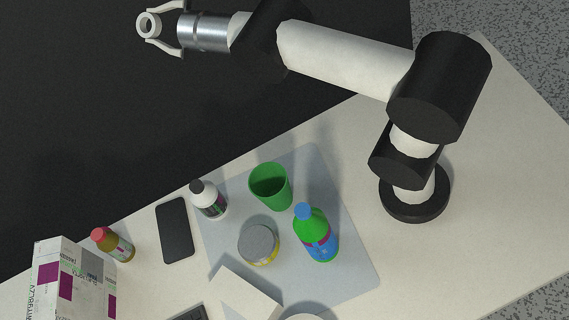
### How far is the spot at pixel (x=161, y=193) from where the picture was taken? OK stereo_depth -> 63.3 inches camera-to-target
63.3 inches

